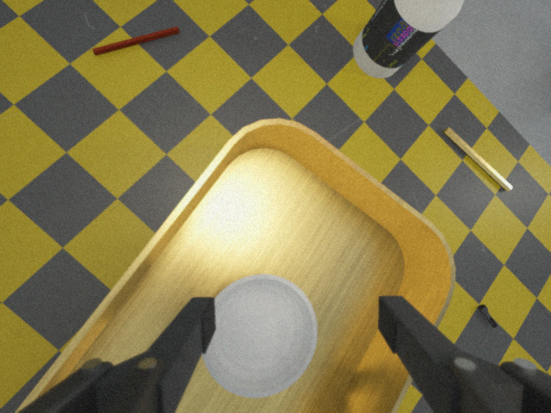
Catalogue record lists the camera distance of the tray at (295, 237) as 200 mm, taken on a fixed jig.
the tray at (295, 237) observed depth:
200 mm
